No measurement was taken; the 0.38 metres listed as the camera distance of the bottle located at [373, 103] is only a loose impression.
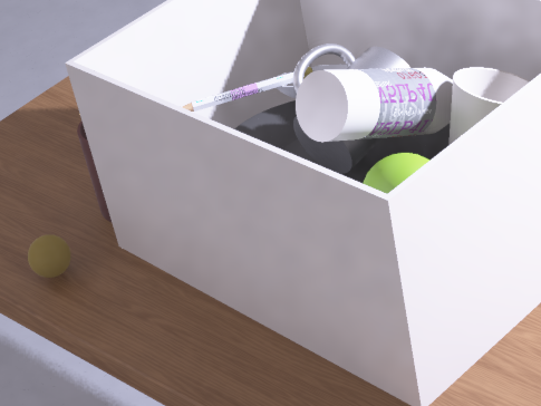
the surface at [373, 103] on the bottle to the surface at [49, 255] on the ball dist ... 0.39 metres.
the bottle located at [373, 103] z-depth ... 1.2 metres.
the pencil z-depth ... 1.42 metres.
